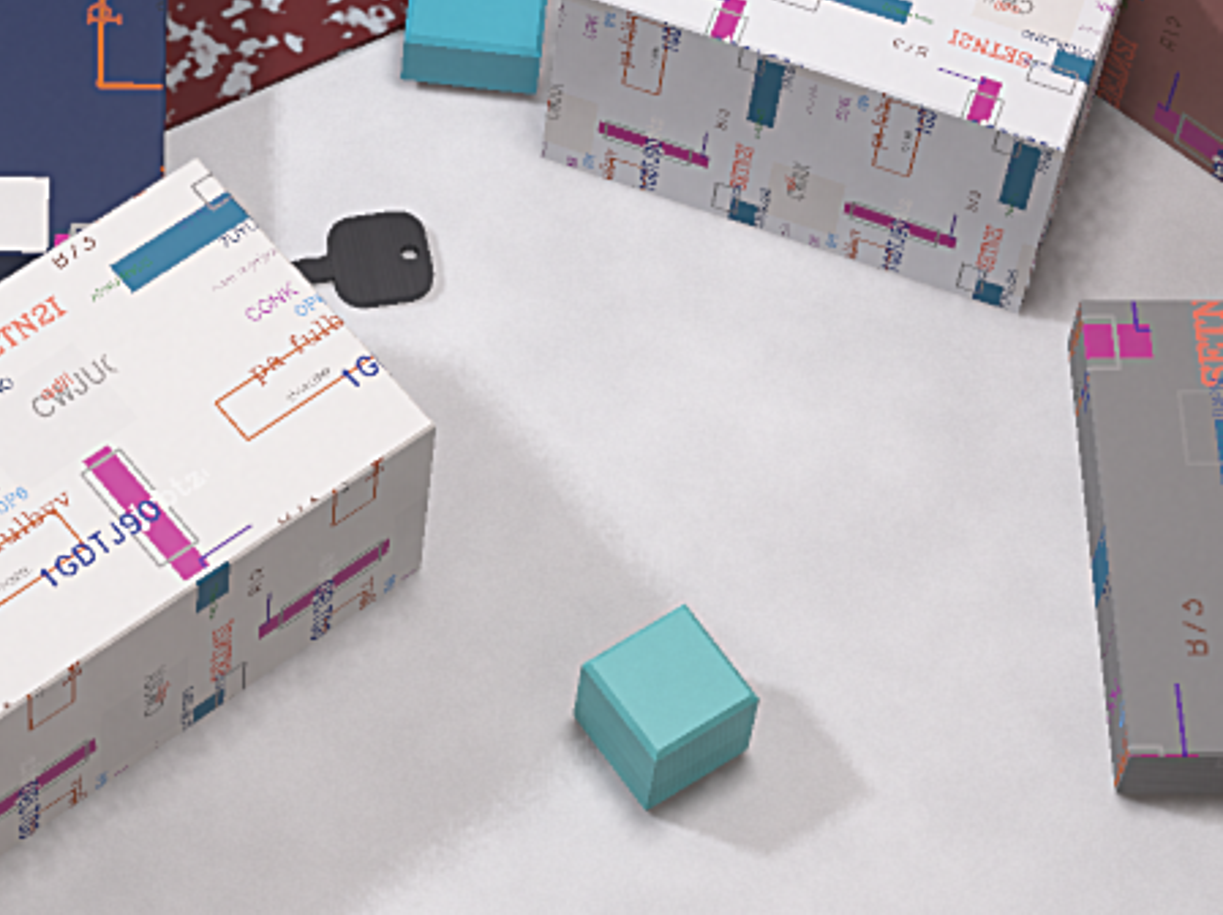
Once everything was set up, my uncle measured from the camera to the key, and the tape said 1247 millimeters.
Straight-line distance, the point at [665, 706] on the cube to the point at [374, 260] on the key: 141 millimeters.
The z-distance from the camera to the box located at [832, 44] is 1200 millimeters.
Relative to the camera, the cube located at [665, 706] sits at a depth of 1165 millimeters.
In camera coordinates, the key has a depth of 1247 millimeters.
